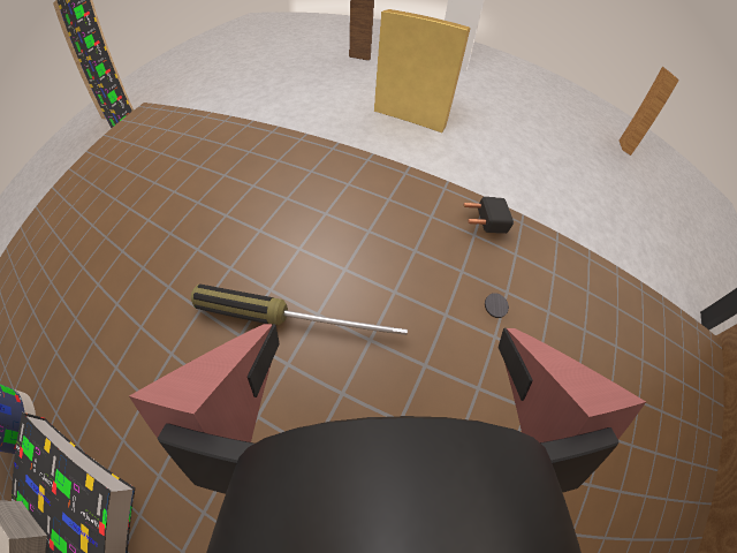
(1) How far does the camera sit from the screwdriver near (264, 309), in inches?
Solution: 7.6 inches.
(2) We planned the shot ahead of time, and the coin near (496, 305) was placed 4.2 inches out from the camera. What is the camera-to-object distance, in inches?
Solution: 4.2 inches.
